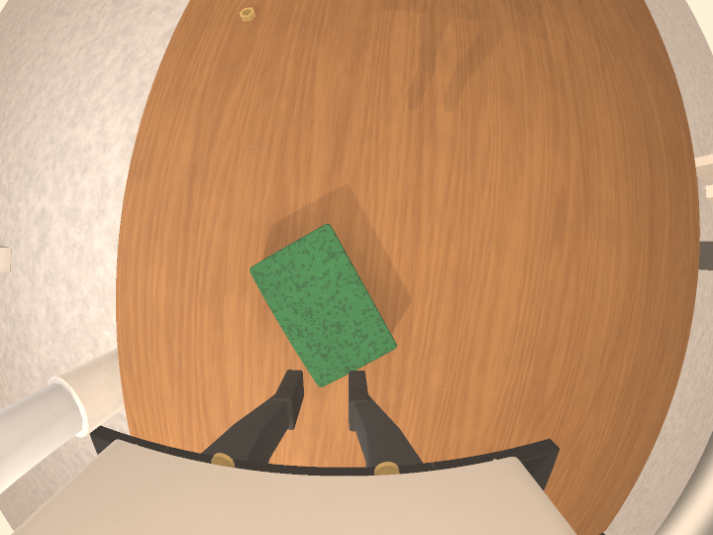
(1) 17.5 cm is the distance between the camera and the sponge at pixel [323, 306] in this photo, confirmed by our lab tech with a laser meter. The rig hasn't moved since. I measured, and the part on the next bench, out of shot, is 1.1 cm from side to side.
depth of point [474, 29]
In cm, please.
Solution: 19.7 cm
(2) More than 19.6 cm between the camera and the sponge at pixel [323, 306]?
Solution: no
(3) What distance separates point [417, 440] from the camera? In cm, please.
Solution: 20.9 cm
